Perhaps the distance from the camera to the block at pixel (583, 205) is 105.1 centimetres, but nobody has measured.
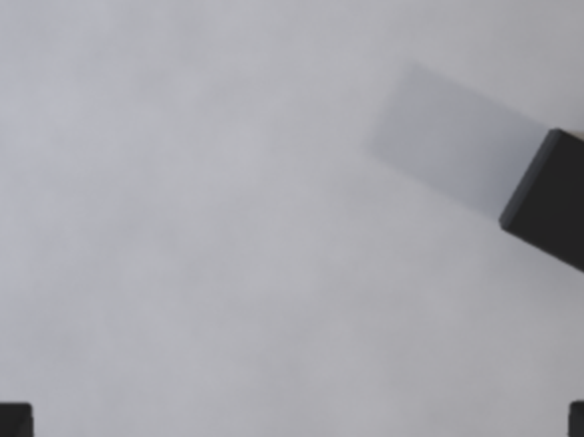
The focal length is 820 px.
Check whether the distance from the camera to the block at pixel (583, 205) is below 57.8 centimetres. yes
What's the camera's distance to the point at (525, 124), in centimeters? 32.2 centimetres
